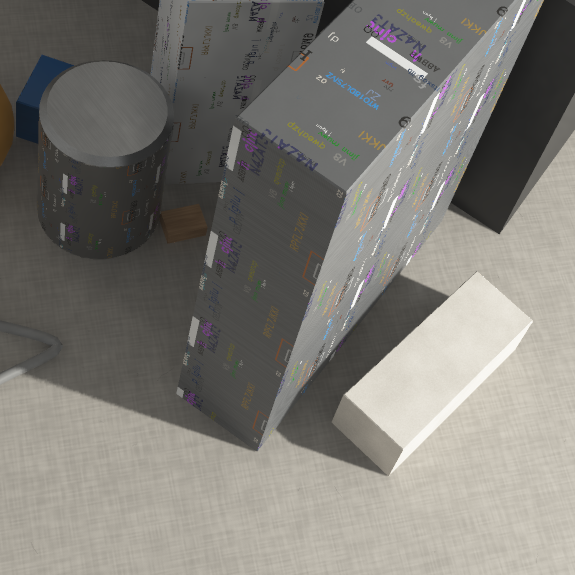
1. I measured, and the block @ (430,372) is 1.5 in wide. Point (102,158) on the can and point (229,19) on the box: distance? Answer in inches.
3.1 in
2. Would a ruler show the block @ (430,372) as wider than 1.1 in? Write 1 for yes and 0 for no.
1
